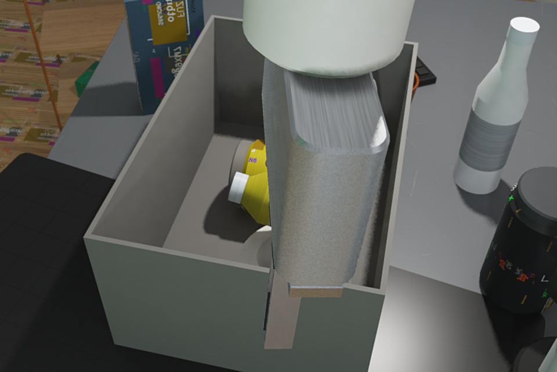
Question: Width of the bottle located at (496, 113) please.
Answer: 5.8 cm

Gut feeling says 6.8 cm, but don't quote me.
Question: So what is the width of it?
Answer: 5.8 cm

